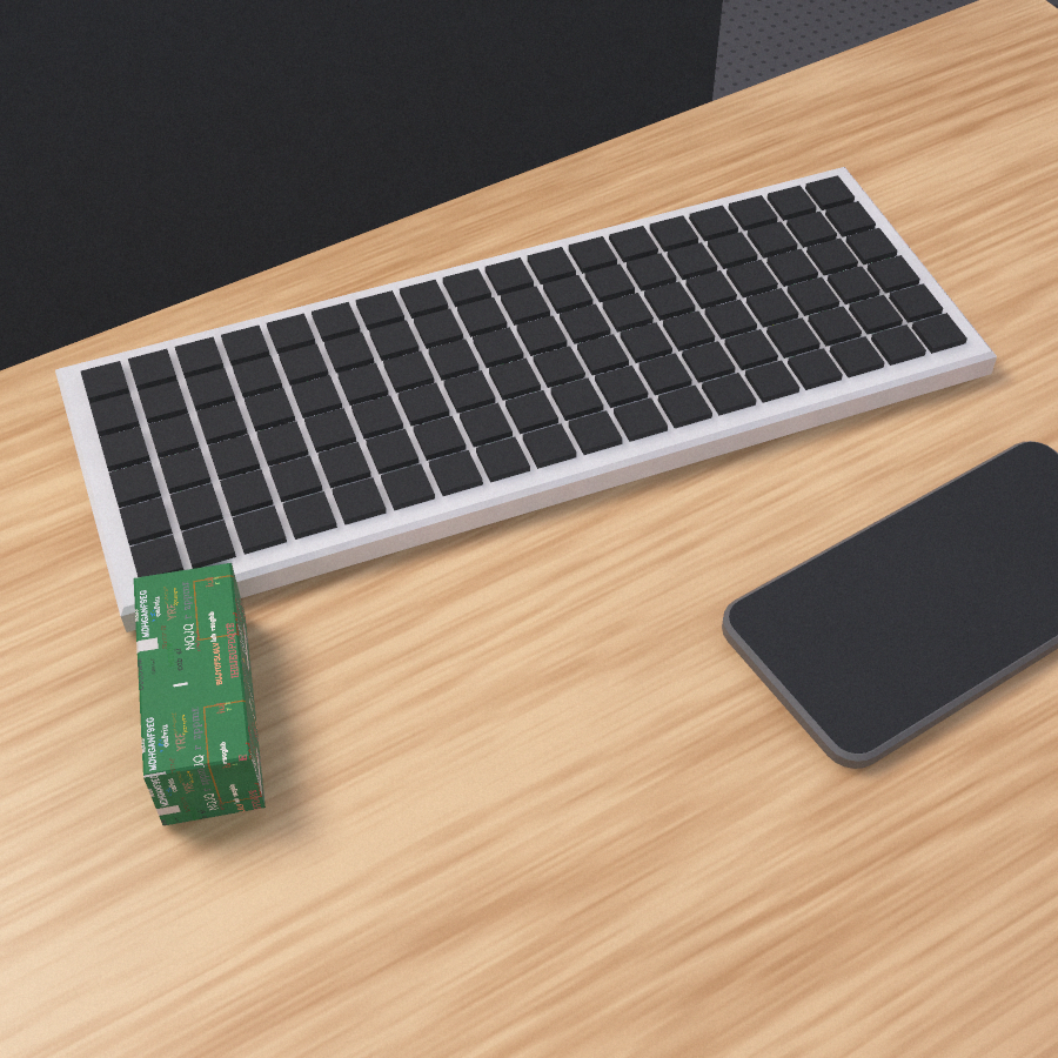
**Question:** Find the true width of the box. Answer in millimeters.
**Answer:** 36 mm

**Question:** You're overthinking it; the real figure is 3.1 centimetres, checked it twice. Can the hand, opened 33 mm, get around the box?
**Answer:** Yes

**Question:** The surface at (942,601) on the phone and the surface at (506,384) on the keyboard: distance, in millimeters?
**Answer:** 163 mm

